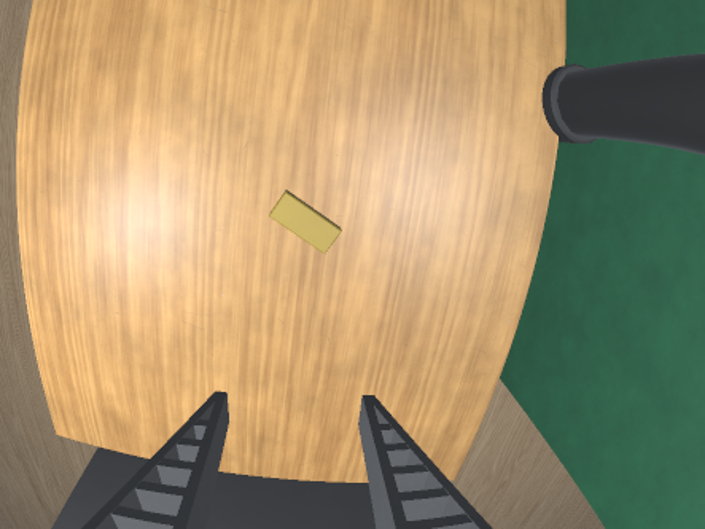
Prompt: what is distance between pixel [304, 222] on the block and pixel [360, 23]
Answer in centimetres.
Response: 20.4 cm

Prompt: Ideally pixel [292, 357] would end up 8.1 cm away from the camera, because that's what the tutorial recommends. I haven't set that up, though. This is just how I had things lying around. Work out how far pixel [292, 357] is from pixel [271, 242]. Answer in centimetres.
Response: 13.3 cm

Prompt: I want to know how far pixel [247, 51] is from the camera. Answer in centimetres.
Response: 31.9 cm

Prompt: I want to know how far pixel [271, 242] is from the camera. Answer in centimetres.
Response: 37.8 cm

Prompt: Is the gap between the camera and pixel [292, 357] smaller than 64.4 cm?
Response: yes

